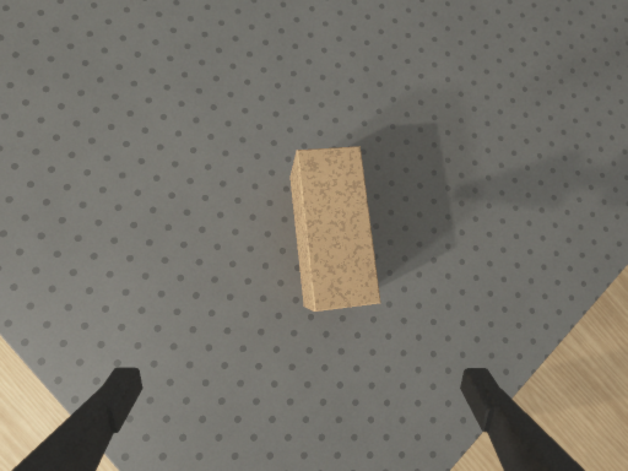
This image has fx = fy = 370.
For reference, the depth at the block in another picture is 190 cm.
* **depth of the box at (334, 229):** 21.6 cm.
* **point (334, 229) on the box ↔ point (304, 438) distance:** 14.8 cm.
